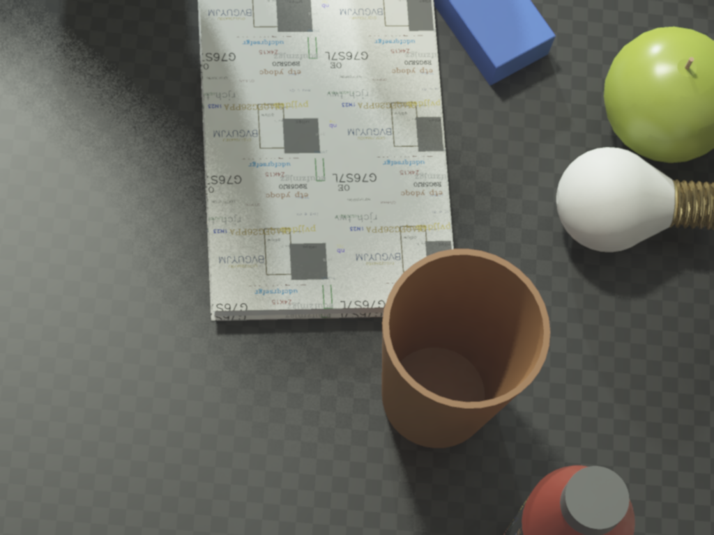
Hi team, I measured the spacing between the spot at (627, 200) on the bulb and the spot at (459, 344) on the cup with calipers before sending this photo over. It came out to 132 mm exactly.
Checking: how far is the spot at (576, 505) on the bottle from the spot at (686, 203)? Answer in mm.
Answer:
261 mm
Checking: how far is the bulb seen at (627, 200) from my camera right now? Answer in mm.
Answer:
1371 mm
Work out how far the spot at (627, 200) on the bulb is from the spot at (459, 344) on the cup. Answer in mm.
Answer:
132 mm
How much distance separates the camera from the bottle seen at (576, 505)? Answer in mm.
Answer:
1211 mm
